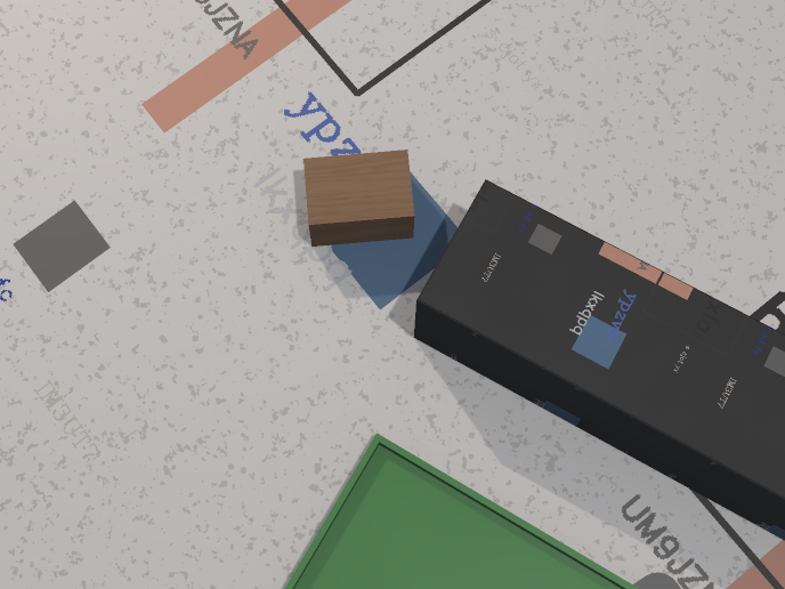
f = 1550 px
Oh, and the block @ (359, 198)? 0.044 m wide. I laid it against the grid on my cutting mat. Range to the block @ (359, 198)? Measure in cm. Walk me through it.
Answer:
Actual size ≈ 4.4 cm (from the question)
Endpoints: (307, 202), (411, 193)
Apparent size = √((411 - 307)² + (202 - 193)²) = 104 px
Distance from the camera = focal length · actual size / apparent size = 1550 · 4.4 / 104 = 65.6 cm
